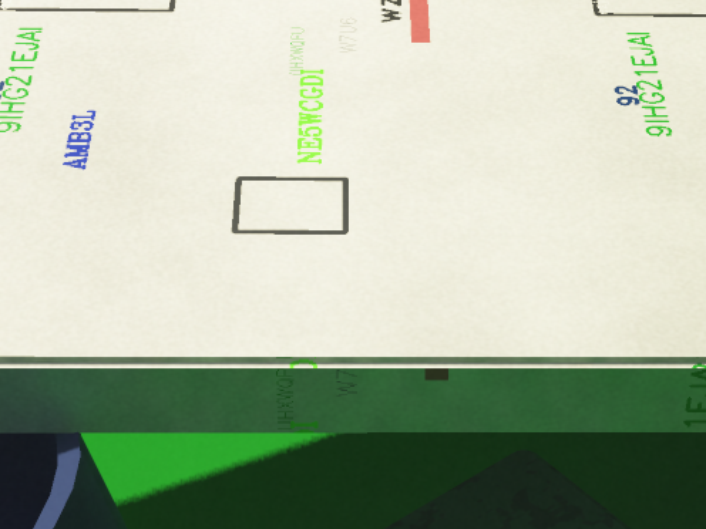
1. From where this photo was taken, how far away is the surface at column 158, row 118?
About 27.4 centimetres
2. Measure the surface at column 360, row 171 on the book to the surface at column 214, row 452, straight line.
About 14.2 centimetres
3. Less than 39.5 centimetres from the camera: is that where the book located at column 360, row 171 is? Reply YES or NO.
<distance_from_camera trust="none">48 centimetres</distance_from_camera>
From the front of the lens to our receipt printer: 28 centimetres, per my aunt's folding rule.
YES
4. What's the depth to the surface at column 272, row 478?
About 37.7 centimetres
